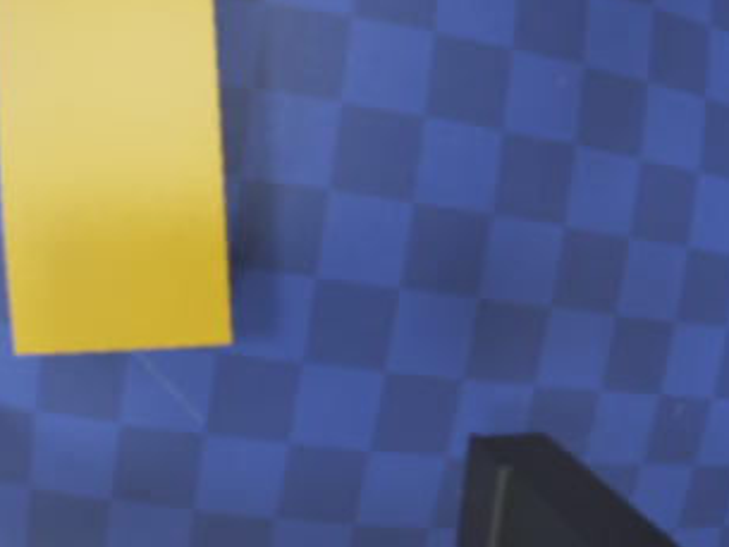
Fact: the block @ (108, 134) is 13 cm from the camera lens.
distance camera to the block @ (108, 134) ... 13 cm
